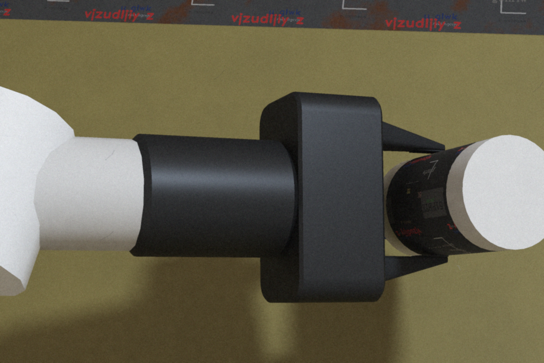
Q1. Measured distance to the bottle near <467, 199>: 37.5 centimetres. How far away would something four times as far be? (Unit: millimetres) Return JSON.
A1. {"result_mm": 1500}

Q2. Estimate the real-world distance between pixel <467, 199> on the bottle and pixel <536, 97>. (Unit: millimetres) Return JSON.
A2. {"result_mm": 174}

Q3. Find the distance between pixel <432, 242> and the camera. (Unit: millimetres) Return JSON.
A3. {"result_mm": 410}

